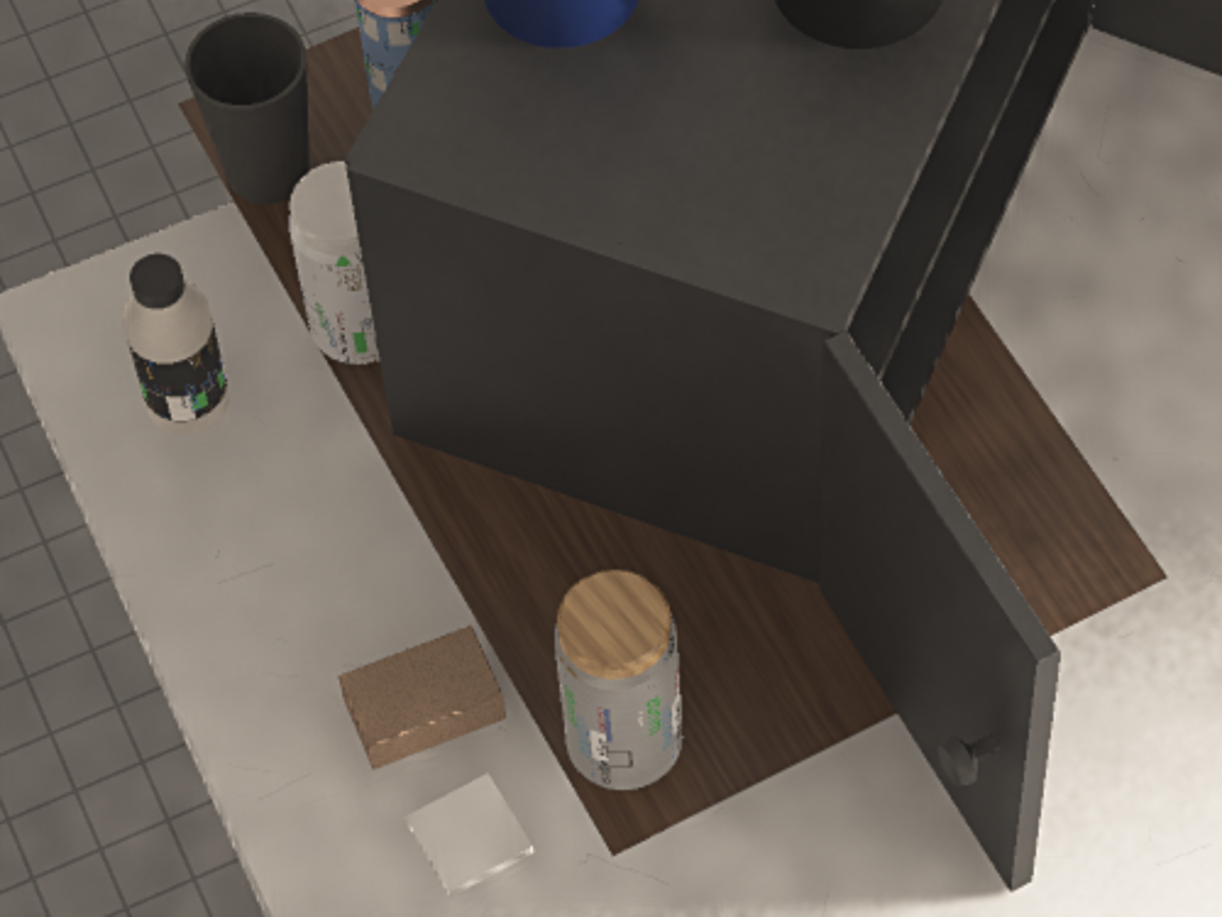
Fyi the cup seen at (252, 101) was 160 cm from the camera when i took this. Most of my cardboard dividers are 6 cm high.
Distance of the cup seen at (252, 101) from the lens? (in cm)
160 cm

